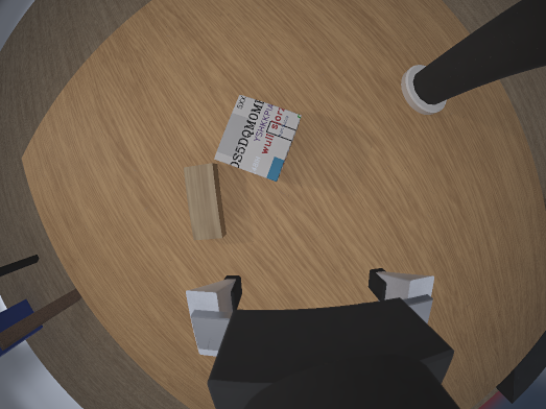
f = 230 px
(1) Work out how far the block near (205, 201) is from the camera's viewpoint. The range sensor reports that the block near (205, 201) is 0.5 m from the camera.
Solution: Seen from the camera, the block near (205, 201) lies at a depth of 0.5 m.
